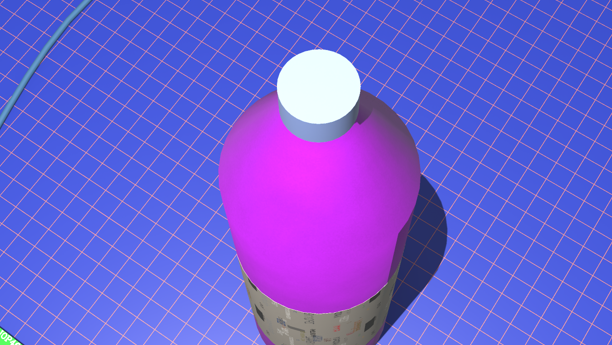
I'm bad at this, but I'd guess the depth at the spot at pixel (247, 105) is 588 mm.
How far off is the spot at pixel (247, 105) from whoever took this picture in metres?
roughly 0.684 metres
